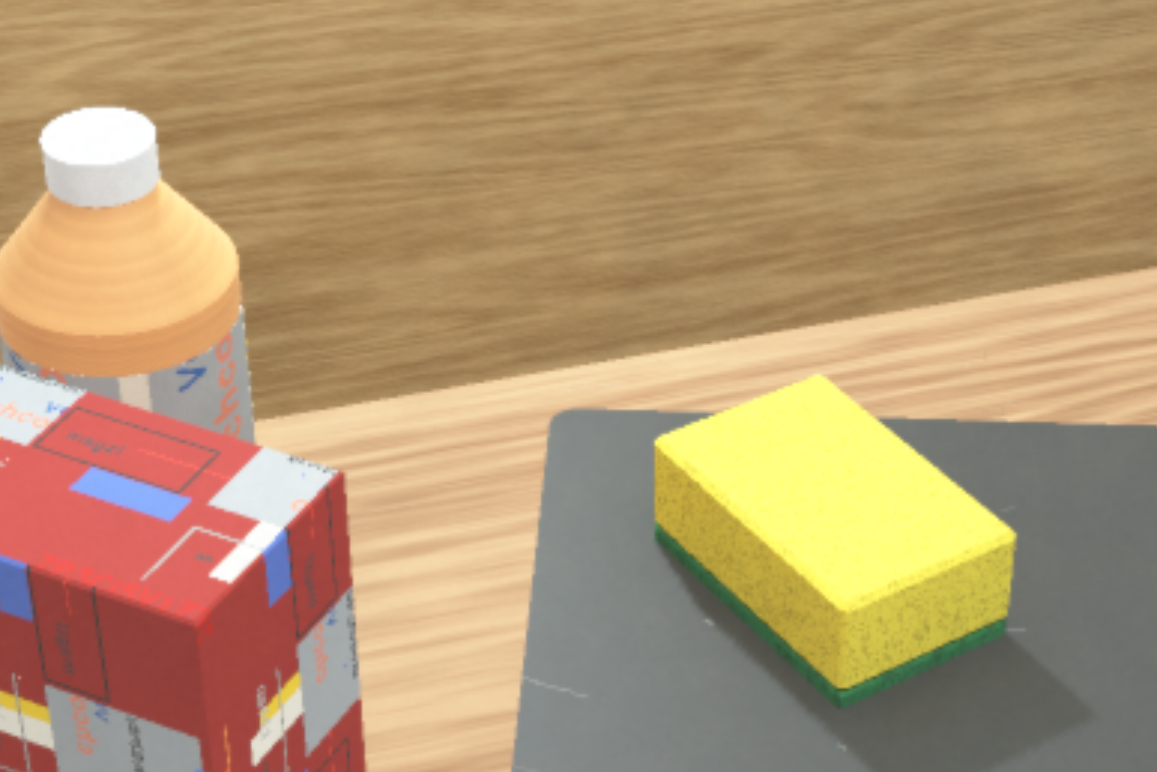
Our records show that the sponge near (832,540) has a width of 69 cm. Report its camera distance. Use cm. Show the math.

69 cm can't be right, so I'll go by the picture.
Actual size ≈ 6.9 cm
Edges: (749, 623), (910, 449)
Size in the image = √((910 − 749)² + (623 − 449)²) = 237 px
Focal length ≈ 2940 px
Distance = focal length × actual size / size in the image = 2940 × 6.9 / 237 = 85.6 cm
